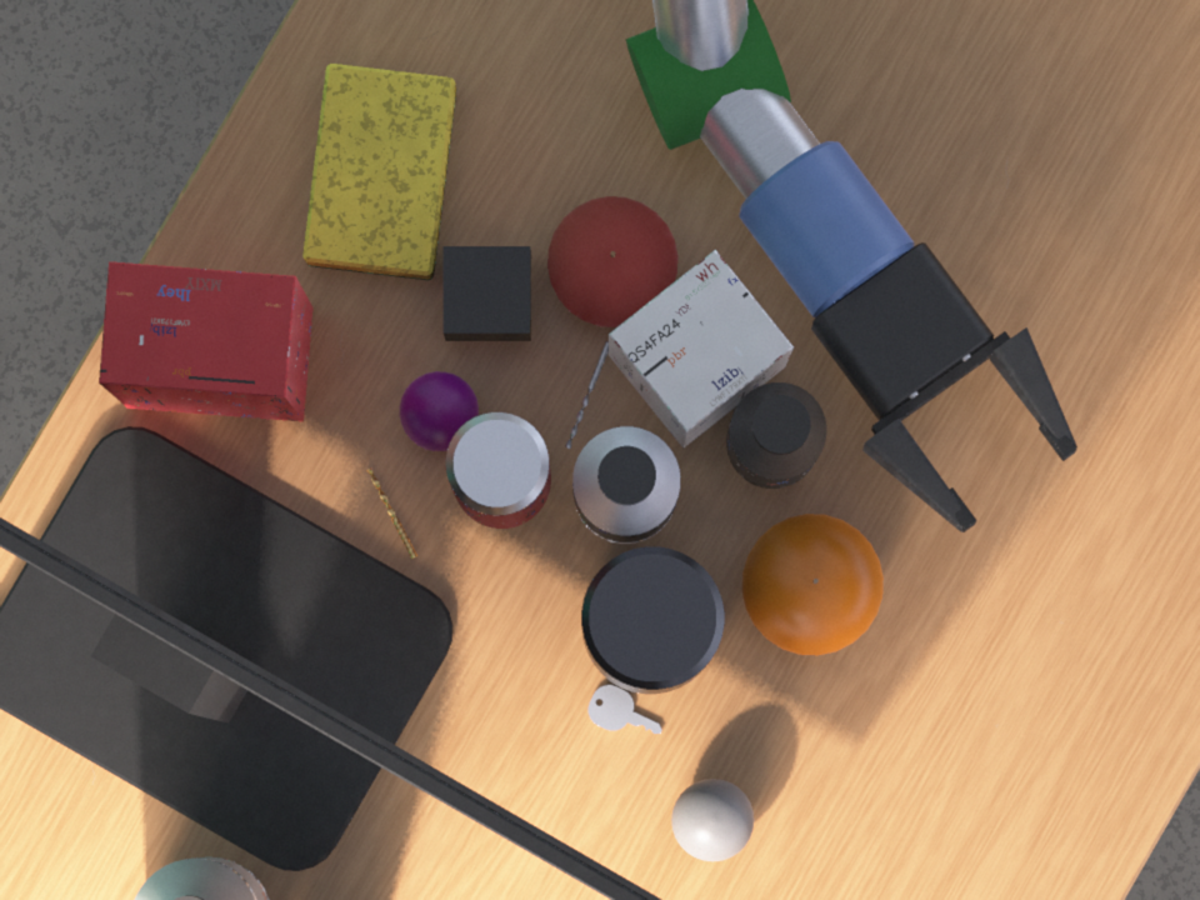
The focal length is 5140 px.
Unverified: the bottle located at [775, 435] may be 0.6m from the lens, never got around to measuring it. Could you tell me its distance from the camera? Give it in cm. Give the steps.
True size ~ 4.9 cm
Opposite edges: (734, 414), (818, 456)
Size in the image = sqrt((818 - 734)**2 + (456 - 414)**2) = 94 px
Depth = focal length * true size / size in the image = 5140 * 4.9 / 94 = 267.9 cm
